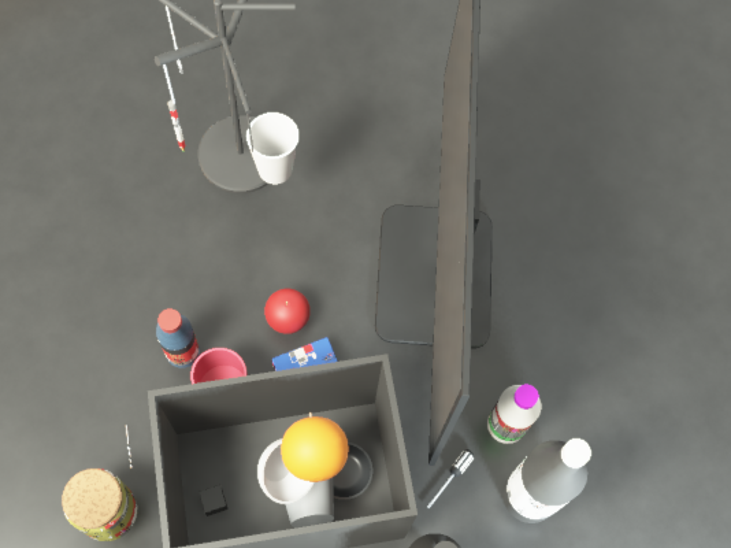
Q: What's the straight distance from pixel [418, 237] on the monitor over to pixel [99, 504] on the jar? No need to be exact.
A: Approximately 61 centimetres.
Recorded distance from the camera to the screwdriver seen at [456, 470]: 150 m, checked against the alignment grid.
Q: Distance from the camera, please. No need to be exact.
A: About 150 centimetres, going by the photo. Is 150 m a typo?
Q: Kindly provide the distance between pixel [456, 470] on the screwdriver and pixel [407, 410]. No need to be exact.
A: Approximately 11 centimetres.
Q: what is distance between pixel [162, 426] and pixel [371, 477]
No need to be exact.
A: Approximately 31 centimetres.
